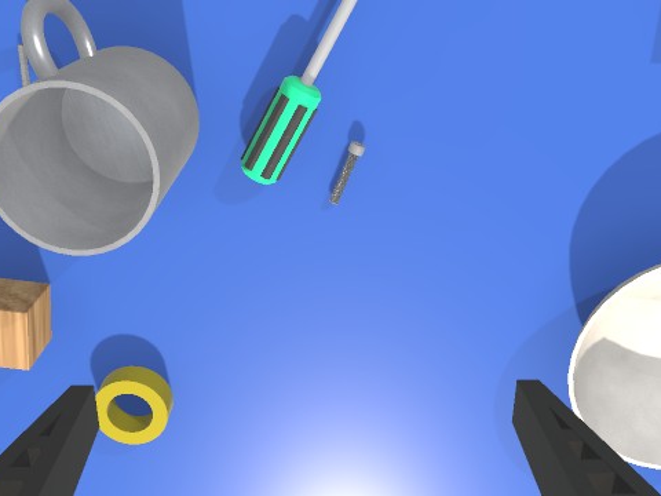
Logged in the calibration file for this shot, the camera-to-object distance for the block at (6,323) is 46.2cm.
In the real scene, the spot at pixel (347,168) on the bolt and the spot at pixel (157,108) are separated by 13cm, point to point.
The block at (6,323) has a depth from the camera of 46.2cm.
